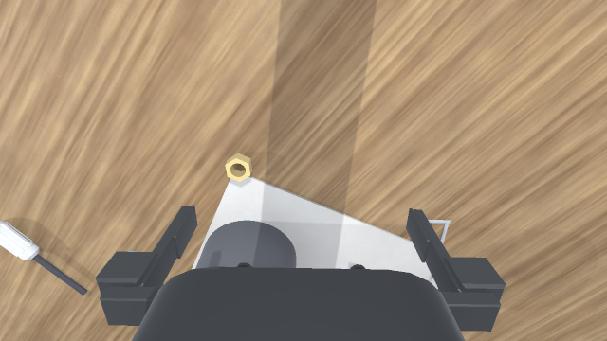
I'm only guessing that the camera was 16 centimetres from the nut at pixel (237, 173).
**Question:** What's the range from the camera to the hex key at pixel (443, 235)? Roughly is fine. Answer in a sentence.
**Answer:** It's roughly 31 centimetres from the lens.

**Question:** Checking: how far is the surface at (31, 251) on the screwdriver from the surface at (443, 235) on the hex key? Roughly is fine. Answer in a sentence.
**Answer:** The distance is about 39 centimetres.

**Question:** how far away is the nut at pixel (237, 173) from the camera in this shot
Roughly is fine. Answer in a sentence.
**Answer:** I'd estimate 27 centimetres.

